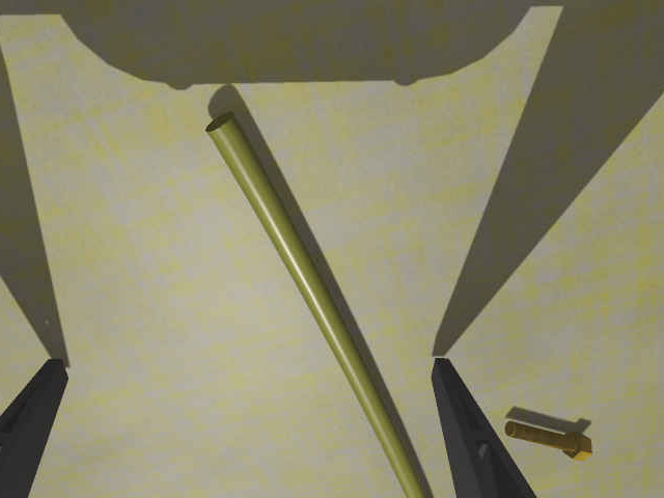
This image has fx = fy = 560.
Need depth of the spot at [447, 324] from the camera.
12.5 cm

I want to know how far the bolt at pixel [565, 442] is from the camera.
14.8 cm

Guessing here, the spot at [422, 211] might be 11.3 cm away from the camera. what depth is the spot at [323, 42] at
8.7 cm

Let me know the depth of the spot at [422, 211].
10.7 cm

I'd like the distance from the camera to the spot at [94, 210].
10.1 cm

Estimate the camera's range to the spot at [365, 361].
13 cm

